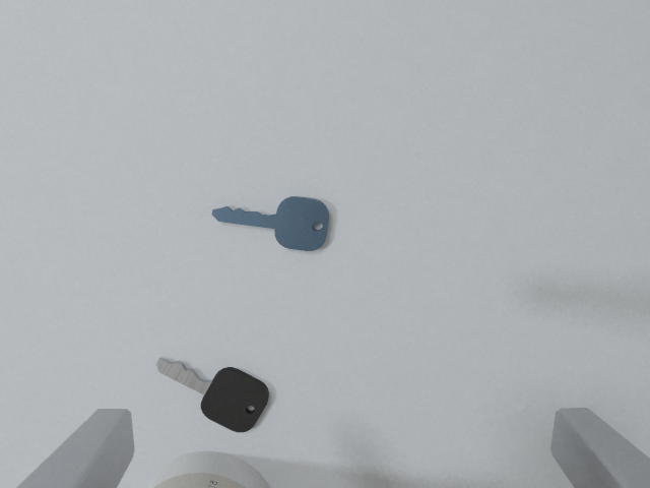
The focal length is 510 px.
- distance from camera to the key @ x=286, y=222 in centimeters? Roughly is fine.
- 20 cm
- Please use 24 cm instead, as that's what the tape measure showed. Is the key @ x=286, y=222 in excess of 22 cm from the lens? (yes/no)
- yes
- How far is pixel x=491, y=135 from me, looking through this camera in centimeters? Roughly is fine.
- 24 cm
